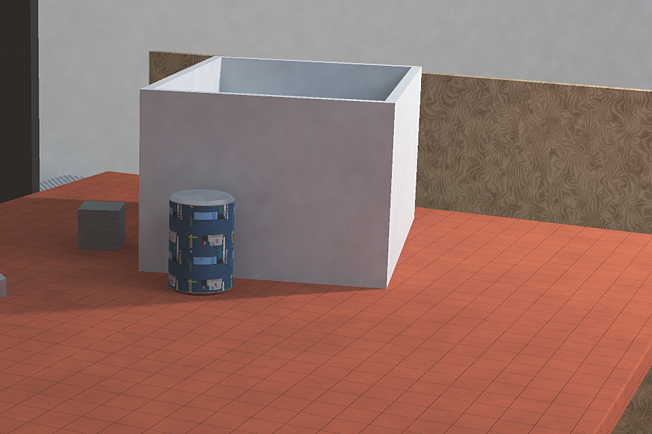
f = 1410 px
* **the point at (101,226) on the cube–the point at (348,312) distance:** 40 cm
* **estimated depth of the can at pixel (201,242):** 158 cm
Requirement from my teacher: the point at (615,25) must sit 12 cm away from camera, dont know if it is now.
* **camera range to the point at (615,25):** 595 cm
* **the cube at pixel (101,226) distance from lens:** 178 cm
